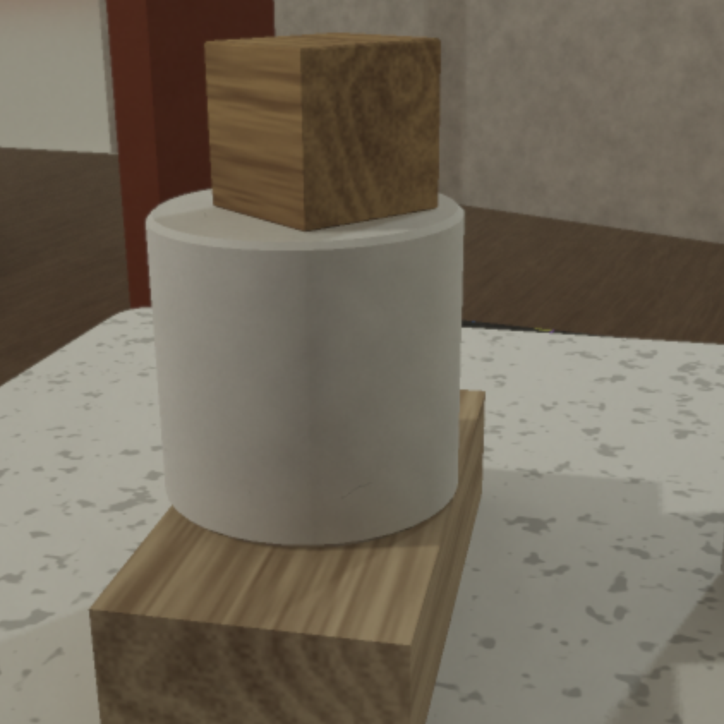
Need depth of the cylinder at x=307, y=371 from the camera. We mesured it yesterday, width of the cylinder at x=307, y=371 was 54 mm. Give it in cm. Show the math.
Actual size ~ 5.4 cm, as given
Opposite edges: (157, 366), (459, 372)
Size in pixels = sqrt((459 - 157)**2 + (372 - 366)**2) = 302 px
Focal length ~ 1170 px
Depth = focal length * actual size / size in pixels = 1170 * 5.4 / 302 = 20.9 cm
